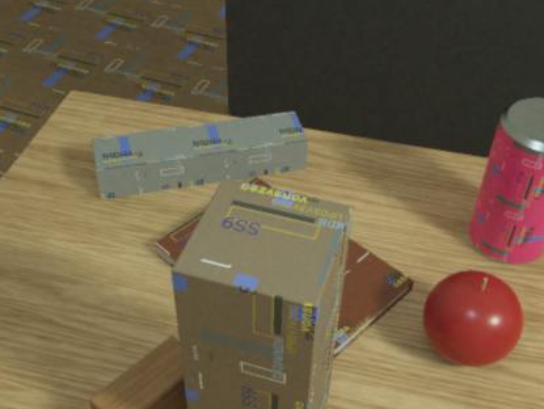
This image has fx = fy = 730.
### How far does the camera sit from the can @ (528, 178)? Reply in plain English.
The camera is 53.6 centimetres from the can @ (528, 178).

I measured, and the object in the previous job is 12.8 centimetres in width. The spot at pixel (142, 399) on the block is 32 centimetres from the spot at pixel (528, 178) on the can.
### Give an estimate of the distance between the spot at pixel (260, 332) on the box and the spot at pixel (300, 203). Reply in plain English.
Straight line: 6.8 centimetres.

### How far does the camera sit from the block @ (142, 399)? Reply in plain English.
Depth: 46.2 centimetres.

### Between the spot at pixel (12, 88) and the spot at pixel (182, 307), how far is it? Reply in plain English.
It comes to 168.3 centimetres.

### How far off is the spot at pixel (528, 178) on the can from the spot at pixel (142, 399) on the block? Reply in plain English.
Straight line: 32 centimetres.

